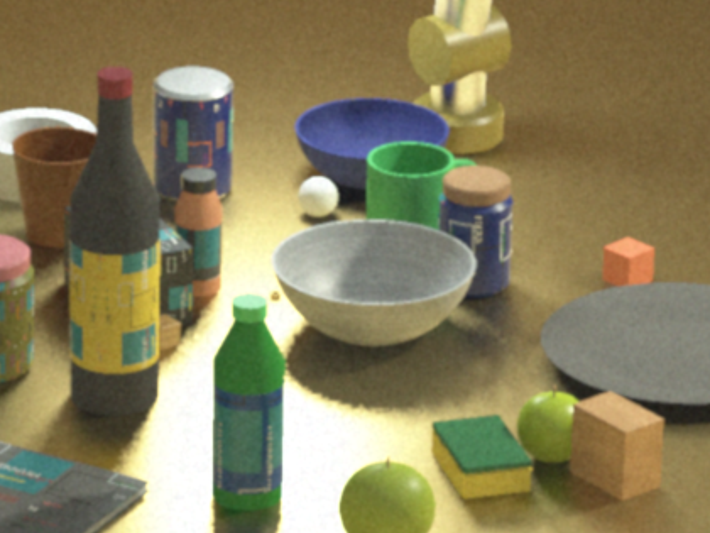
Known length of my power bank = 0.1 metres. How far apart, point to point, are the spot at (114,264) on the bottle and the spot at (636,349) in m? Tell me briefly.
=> Just about 0.5 metres.
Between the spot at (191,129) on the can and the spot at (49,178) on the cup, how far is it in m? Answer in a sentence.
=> It's about 0.17 metres.
